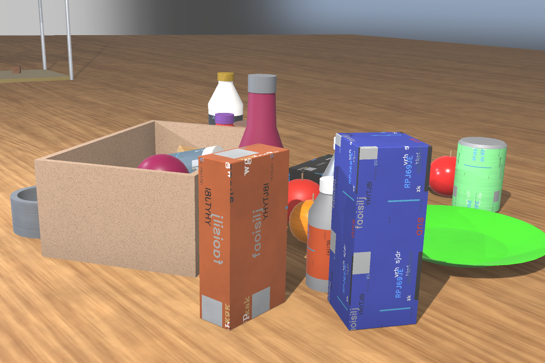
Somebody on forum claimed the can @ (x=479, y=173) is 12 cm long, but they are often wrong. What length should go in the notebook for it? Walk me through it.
Depth ≈ 103.2 cm
Edge pixels: (474, 207), (483, 137)
Apparent size = √((483 − 474)² + (207 − 137)²) = 71 px
Focal length ≈ 670 px
True size = depth × apparent size / focal length = 103.2 × 71 / 670 = 10.9 cm
